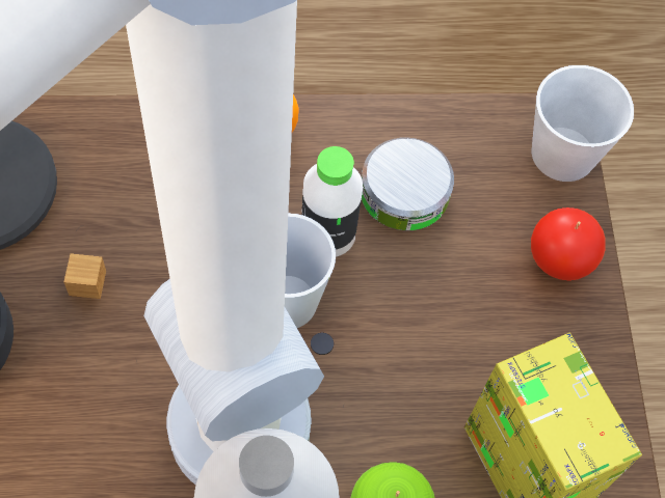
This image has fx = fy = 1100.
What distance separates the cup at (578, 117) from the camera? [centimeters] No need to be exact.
106 cm
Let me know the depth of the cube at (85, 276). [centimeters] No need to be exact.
95 cm
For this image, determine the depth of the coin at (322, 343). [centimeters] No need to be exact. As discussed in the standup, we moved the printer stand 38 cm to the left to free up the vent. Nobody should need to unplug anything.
96 cm
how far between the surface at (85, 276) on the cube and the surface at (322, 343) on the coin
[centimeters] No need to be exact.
21 cm
